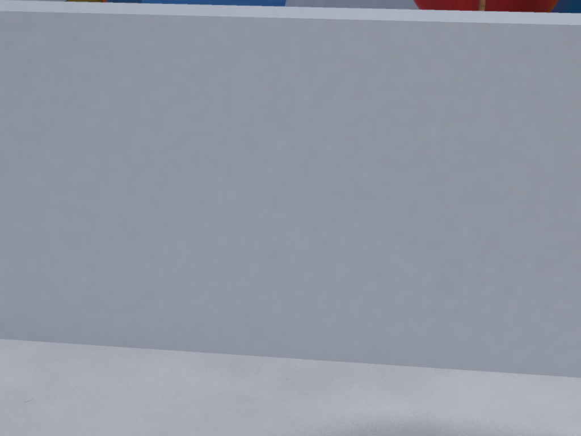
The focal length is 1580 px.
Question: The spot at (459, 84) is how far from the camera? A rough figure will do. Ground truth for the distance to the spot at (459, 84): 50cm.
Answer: The distance between the lens and the spot at (459, 84) is 50cm.

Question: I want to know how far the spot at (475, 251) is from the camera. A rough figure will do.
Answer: The camera is separated from the spot at (475, 251) by 52cm.

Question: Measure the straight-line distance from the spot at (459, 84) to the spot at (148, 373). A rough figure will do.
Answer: Going straight from the spot at (459, 84) to the spot at (148, 373) covers 15cm.

